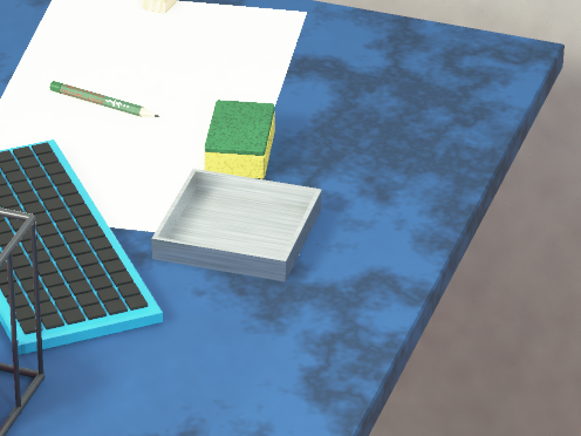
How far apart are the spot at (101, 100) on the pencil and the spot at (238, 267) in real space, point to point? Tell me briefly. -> Around 0.32 m, point to point.
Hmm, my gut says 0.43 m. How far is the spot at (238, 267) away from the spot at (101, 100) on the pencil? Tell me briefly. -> ~0.32 m
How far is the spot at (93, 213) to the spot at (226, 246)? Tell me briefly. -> approx 0.13 m
